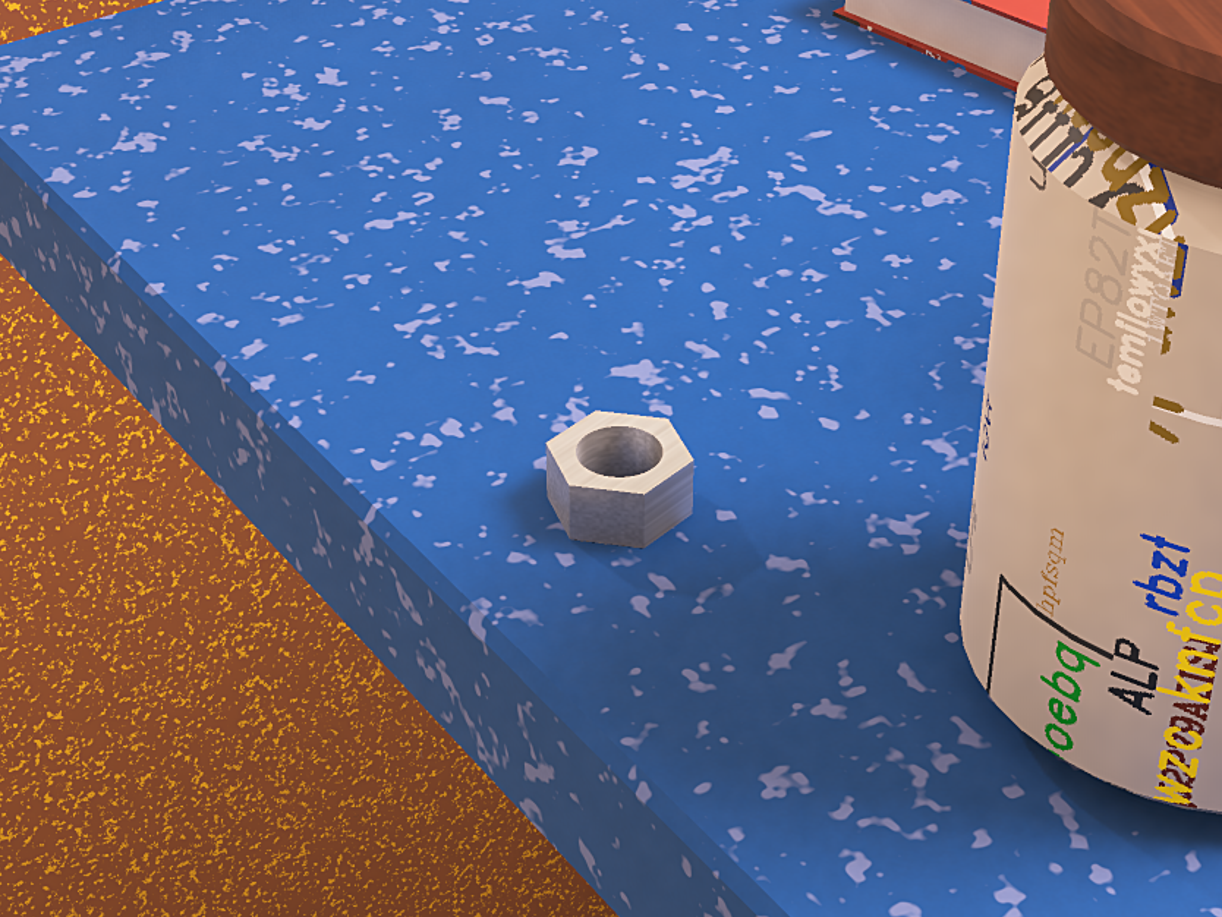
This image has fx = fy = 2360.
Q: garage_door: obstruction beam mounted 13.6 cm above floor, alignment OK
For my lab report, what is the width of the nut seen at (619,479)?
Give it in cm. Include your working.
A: Depth ≈ 34.7 cm
Opposite edges: (547, 479), (692, 479)
Size in the image = 692 - 547 = 145 px
Real size = depth * size in the image / focal length = 34.7 * 145 / 2360 = 2.1 cm
